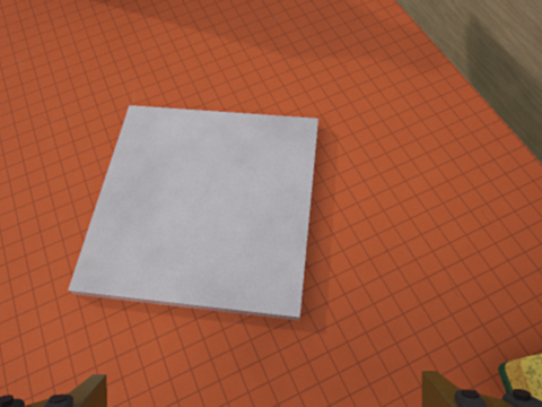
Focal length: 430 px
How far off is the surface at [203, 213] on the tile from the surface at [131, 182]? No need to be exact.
About 4 centimeters

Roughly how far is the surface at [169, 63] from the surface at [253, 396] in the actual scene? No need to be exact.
About 20 centimeters

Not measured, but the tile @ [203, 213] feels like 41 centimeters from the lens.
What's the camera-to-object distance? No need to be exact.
About 22 centimeters

